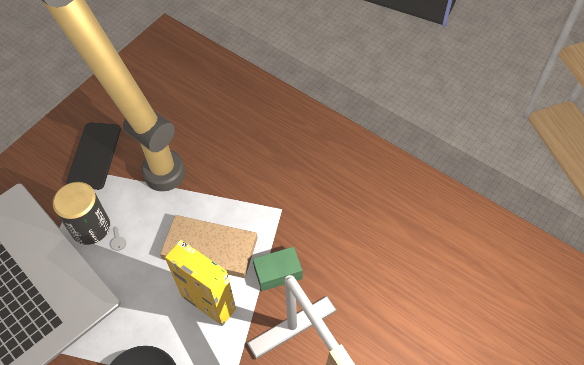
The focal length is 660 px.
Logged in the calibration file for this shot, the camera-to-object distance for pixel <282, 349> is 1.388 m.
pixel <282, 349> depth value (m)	1.388
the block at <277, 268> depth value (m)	1.431
